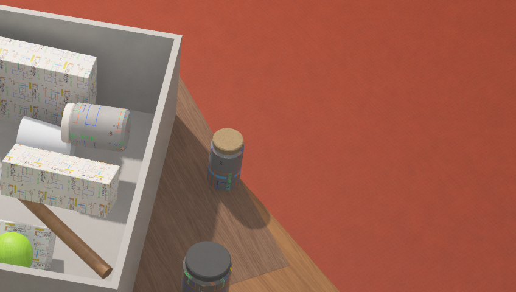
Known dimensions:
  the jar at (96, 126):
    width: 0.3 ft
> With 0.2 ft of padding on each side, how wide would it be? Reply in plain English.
It works out to 0.7 ft.
